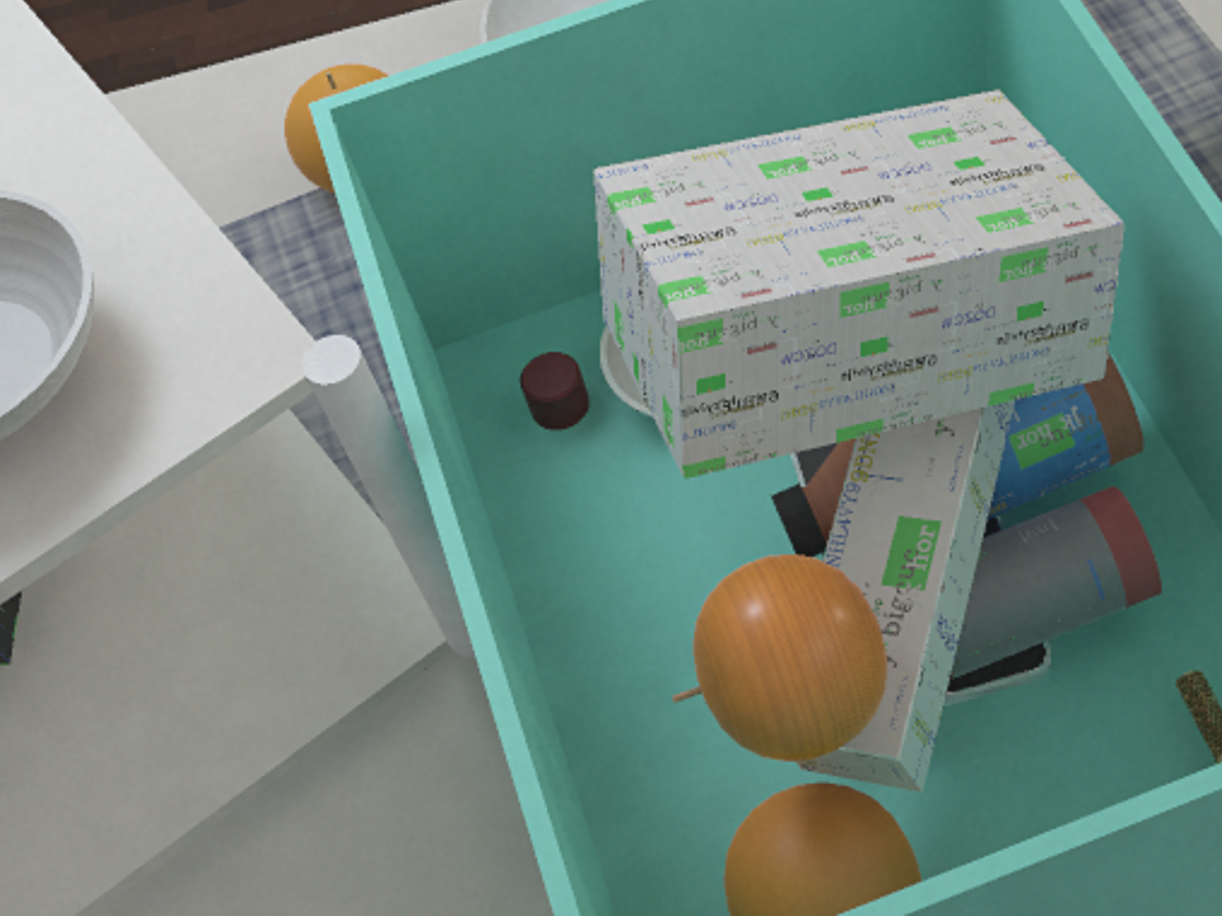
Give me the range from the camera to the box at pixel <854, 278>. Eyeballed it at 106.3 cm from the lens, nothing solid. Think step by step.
Actual size ≈ 19.0 cm
Opposite edges: (608, 330), (1121, 227)
Size in pixels = √((1121 − 608)² + (330 − 227)²) = 523 px
Focal length ≈ 1920 px
Depth = focal length × actual size ÷ size in pixels = 1920 × 19.0 ÷ 523 = 69.8 cm
